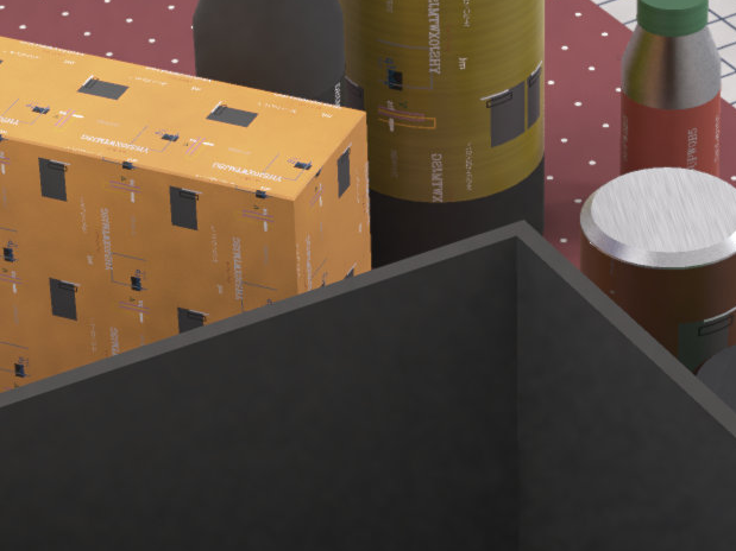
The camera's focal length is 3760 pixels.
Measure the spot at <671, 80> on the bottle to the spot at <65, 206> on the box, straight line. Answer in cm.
30
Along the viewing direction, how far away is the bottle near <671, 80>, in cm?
156
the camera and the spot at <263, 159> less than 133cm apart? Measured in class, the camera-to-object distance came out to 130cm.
Yep
